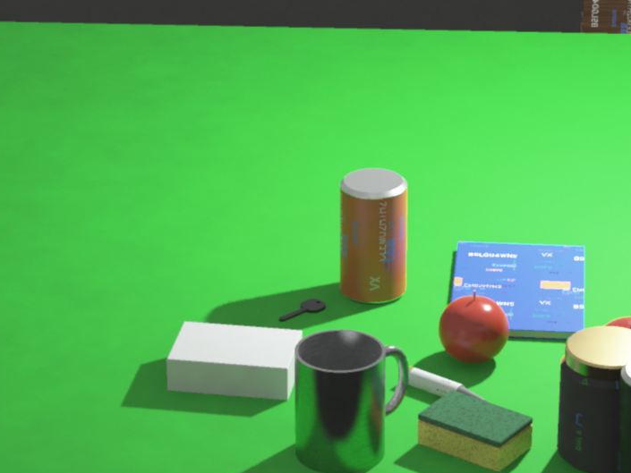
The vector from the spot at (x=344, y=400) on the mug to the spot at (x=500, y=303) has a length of 1.2 ft.
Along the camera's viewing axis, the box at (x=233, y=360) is 7.7 ft out.
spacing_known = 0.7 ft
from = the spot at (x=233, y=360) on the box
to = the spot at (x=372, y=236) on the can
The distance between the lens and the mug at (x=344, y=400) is 7 ft.
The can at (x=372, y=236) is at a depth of 7.9 ft.
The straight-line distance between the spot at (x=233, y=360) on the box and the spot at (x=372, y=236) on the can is 0.7 ft.
